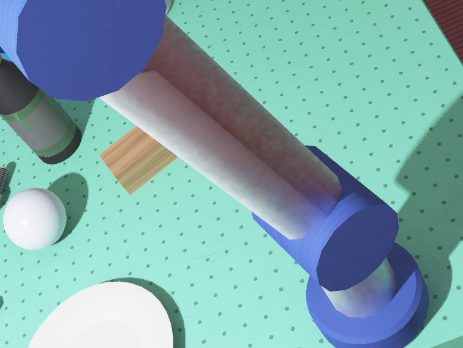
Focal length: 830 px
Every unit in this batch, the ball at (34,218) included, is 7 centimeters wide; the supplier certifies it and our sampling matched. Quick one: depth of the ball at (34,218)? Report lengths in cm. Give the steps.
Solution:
Physical size = 7.0 cm (as stated)
Edges: (12, 241), (56, 196)
Size in the image = sqrt((56 - 12)^2 + (241 - 196)^2) = 63 px
Distance = focal length * physical size / size in the image = 830 * 7.0 / 63 = 92.2 cm
